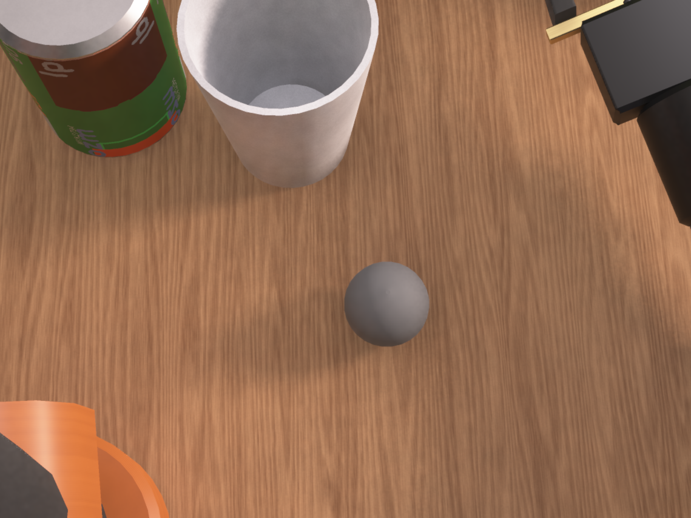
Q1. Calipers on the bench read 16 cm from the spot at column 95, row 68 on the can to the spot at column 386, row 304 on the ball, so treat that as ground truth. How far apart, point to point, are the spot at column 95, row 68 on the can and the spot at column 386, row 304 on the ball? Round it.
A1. 16 cm

